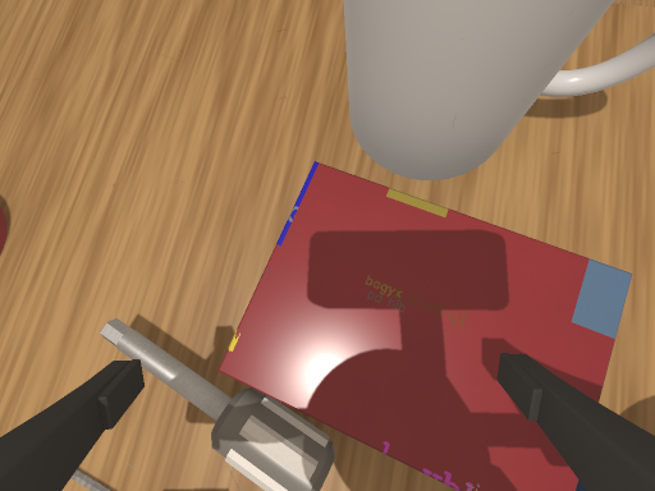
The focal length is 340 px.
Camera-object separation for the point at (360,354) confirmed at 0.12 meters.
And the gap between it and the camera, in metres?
It's 0.12 m.
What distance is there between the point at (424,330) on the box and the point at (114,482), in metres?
I get 0.141 m.
